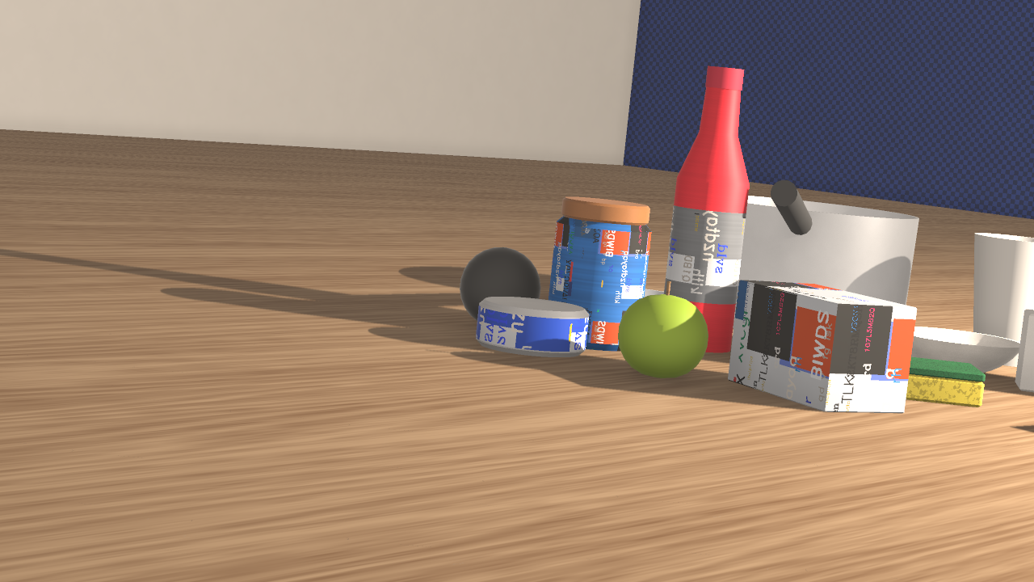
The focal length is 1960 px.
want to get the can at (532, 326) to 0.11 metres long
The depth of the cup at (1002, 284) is 1.71 metres.
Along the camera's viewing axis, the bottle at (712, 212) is 1.58 metres out.
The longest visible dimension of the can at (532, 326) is 0.08 metres.
